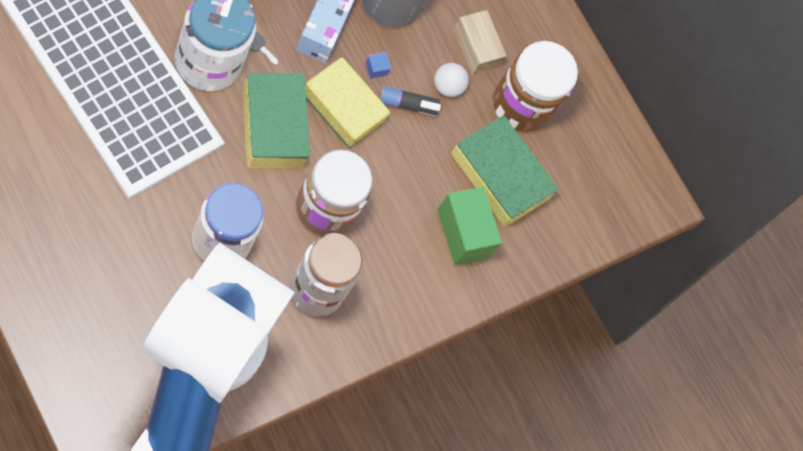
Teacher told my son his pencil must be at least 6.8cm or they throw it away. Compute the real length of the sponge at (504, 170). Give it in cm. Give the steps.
Distance ≈ 229.0 cm
Edge pixels: (475, 131), (532, 209)
Size in the image = sqrt((532 - 475)^2 + (209 - 131)^2) = 97 px
Focal length ≈ 1980 px
Physical size = distance * size in the image / focal length = 229.0 * 97 / 1980 = 11.2 cm
